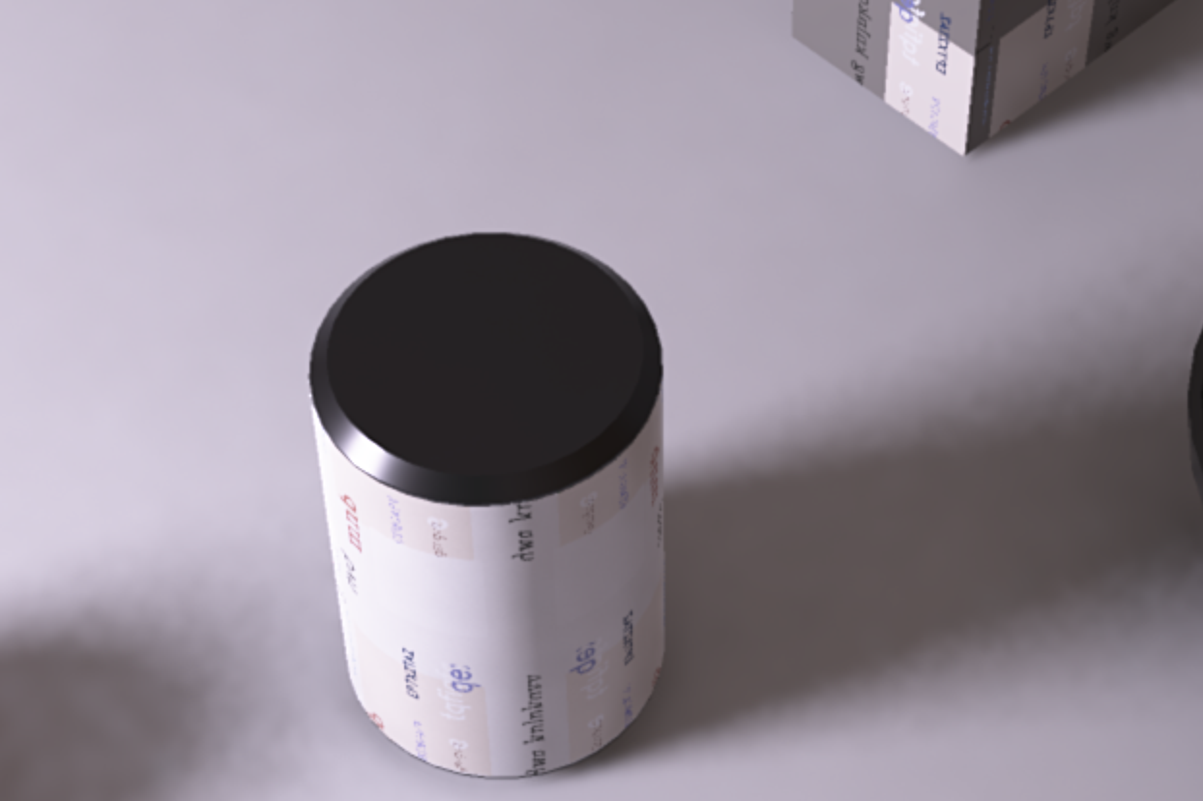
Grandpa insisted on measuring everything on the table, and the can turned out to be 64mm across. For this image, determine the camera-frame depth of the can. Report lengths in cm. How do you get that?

True span ≈ 6.4 cm, as given
Edge pixels: (327, 505), (662, 505)
Apparent span = 662 - 327 = 335 px
Focal length ≈ 3030 px
Distance from the camera = focal length · true span / apparent span = 3030 · 6.4 / 335 = 57.9 cm
